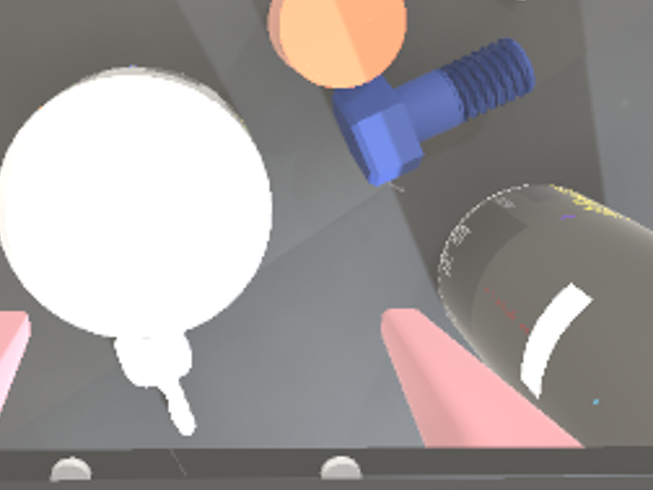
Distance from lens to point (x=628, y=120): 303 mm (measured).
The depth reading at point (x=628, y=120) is 303 mm.
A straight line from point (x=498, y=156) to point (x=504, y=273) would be 63 mm long.
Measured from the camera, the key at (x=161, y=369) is 299 mm away.
